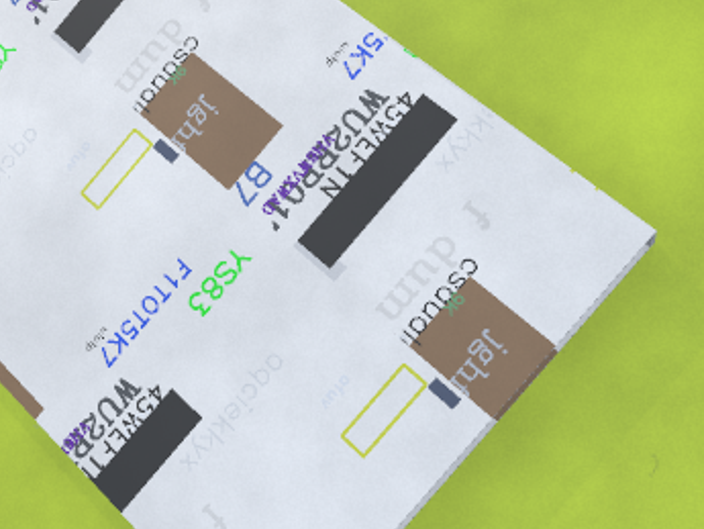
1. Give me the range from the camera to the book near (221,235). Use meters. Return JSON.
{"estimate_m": 0.328}
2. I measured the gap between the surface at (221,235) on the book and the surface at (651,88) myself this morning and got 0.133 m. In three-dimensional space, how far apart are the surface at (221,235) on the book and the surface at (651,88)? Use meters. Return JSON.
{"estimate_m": 0.133}
